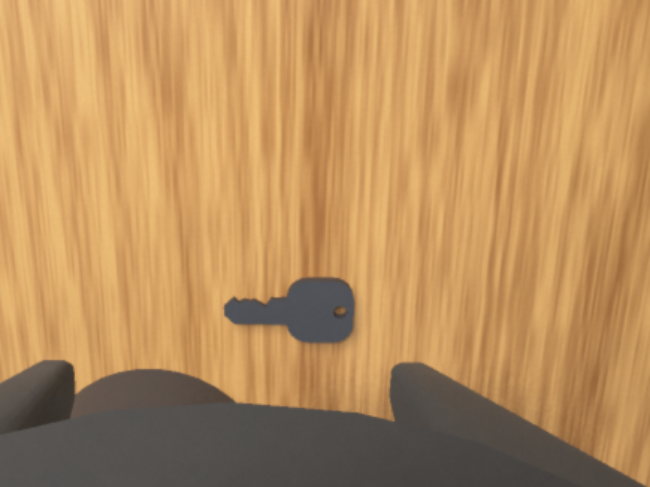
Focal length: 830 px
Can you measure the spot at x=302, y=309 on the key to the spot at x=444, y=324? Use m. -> approximately 0.042 metres
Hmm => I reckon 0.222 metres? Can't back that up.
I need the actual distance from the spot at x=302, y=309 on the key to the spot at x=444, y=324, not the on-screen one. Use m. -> approximately 0.042 metres
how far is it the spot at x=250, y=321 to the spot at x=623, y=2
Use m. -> approximately 0.13 metres
